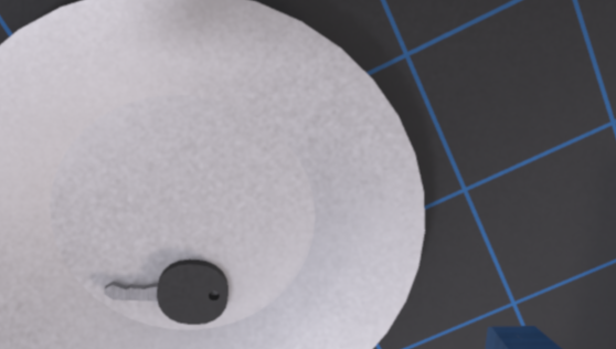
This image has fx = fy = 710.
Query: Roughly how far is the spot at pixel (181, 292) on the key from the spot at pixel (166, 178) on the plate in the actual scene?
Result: 4.3 cm
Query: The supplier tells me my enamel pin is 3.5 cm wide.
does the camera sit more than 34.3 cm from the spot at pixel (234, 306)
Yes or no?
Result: no
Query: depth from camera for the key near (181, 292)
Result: 24.9 cm
